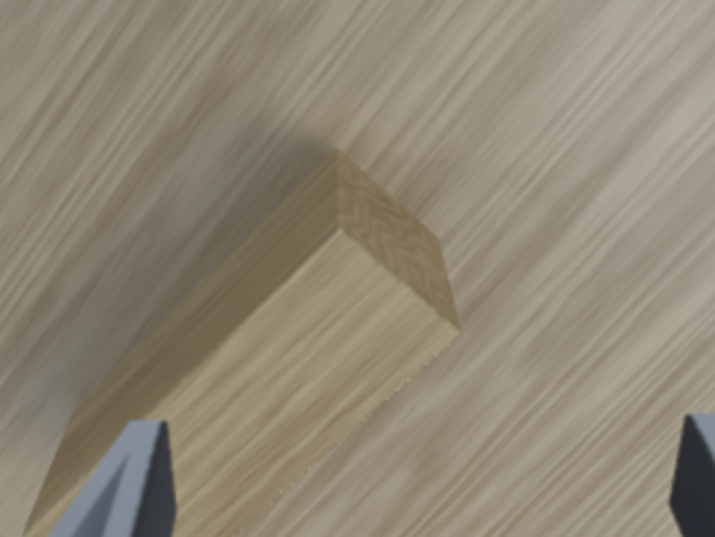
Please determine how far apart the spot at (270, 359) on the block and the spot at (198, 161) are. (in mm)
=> 72
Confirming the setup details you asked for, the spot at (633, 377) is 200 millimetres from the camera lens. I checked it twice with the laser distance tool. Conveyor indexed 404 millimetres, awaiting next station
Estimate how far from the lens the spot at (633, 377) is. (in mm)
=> 200
